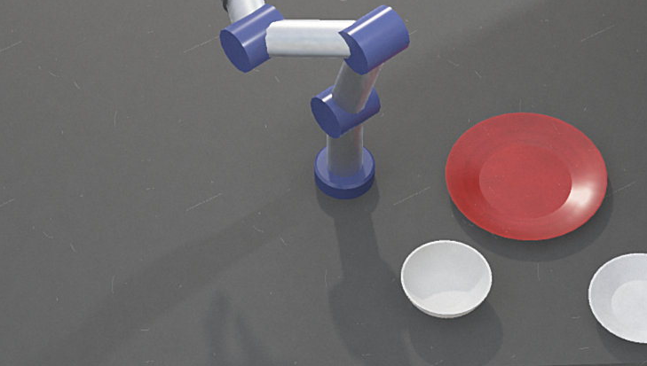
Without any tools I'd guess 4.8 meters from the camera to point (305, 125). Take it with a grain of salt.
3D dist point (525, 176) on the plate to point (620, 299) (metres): 0.3
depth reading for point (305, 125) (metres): 4.1
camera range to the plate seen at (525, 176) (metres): 4.1
